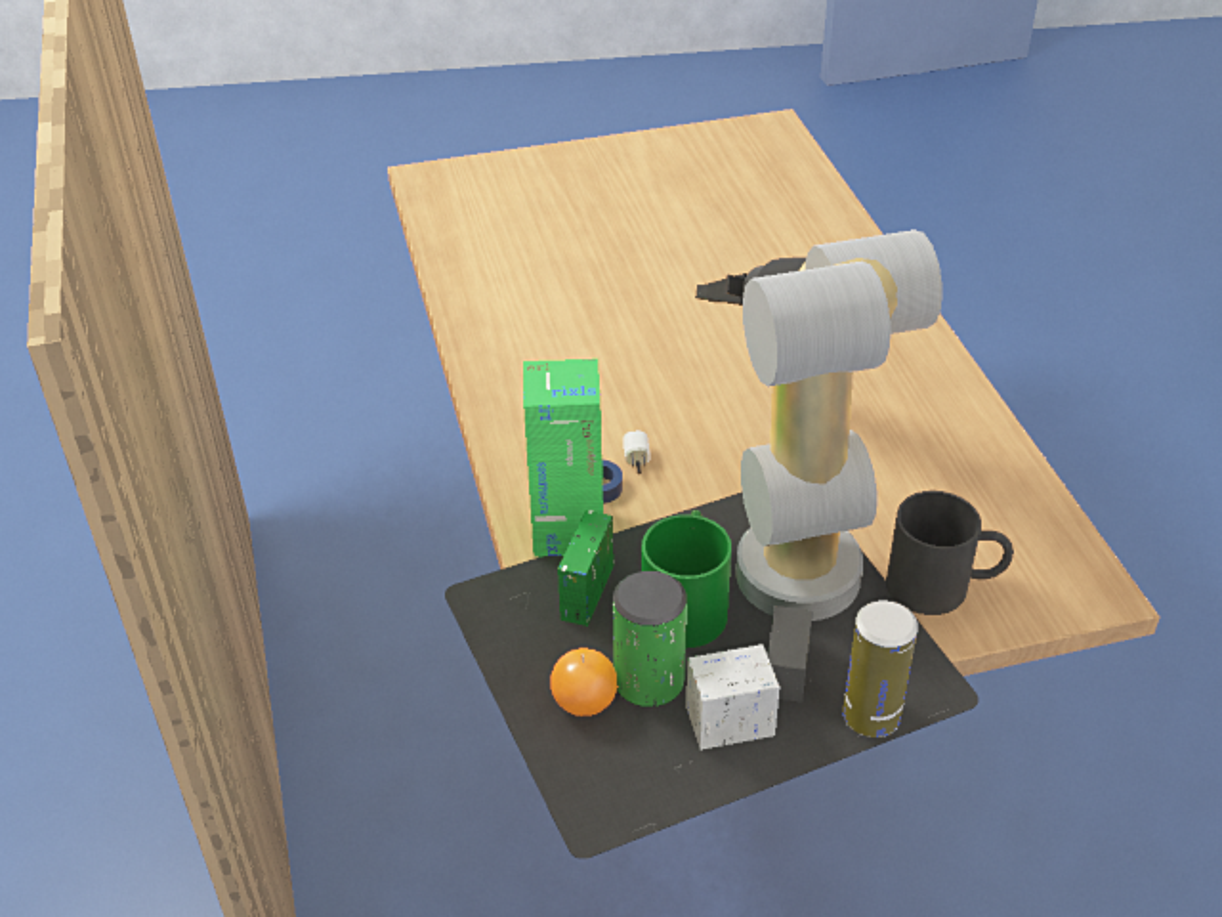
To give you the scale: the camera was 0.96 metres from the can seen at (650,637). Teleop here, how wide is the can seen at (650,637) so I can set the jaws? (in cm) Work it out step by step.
Depth ≈ 96.0 cm (from the question)
Edges: (613, 639), (684, 639)
Size in the image = 684 − 613 = 71 px
Focal length ≈ 1480 px
Actual size = depth × size in the image / focal length = 96.0 × 71 / 1480 = 4.6 cm
